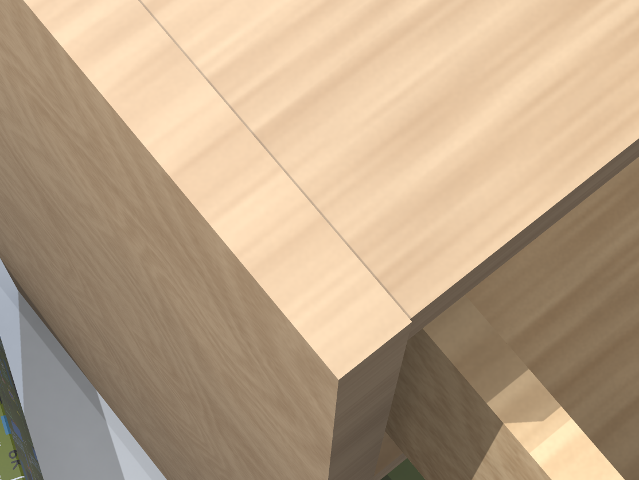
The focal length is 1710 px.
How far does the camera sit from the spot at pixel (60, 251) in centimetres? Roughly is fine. It's about 42 centimeters away.
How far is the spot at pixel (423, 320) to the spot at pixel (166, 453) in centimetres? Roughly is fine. 36 centimeters
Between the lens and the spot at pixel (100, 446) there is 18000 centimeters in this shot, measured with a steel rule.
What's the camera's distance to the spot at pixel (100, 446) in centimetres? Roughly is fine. About 68 centimeters, going by the photo. Is 18000 centimeters a typo?
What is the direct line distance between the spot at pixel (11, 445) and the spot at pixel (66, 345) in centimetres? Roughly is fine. About 7 centimeters.
